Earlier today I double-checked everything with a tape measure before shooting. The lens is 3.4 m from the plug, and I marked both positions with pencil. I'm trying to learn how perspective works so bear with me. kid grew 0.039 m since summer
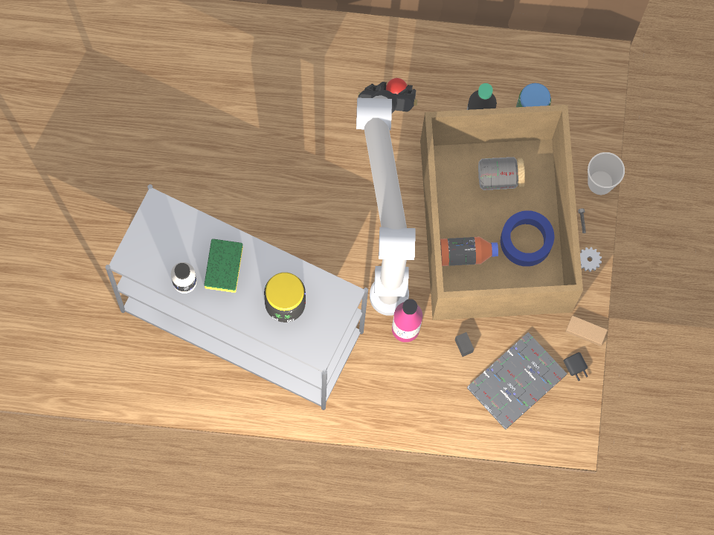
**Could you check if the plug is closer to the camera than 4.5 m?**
Yep.

